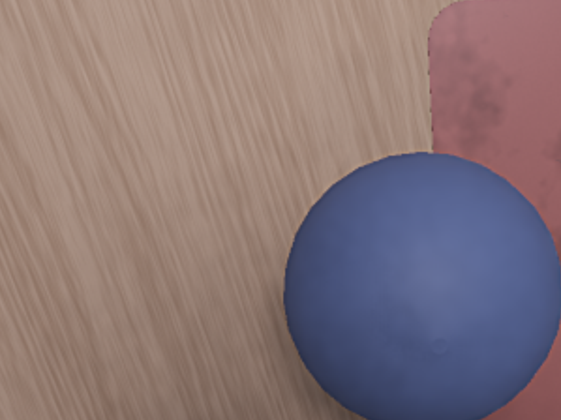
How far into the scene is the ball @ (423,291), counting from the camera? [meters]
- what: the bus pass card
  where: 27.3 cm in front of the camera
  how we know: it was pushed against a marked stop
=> 0.155 m
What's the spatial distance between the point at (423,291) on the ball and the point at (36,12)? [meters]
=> 0.125 m
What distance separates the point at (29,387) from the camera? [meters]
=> 0.238 m
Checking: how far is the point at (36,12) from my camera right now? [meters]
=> 0.212 m
